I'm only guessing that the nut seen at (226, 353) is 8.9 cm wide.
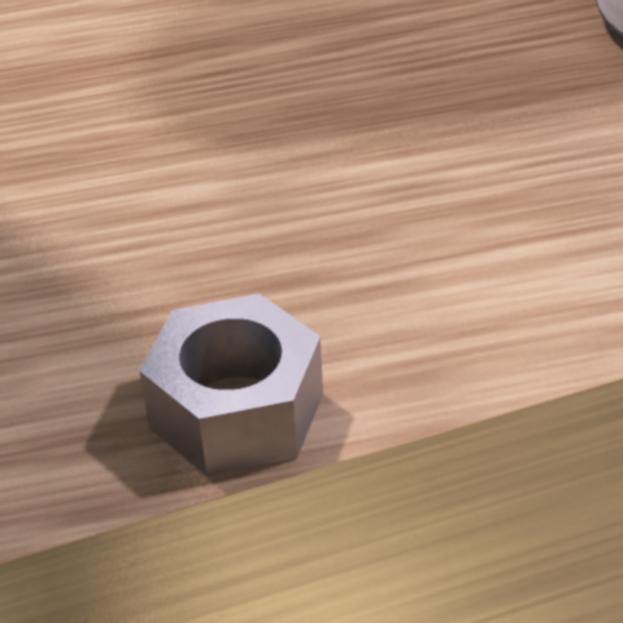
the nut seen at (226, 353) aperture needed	2.9 cm
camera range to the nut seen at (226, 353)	25 cm
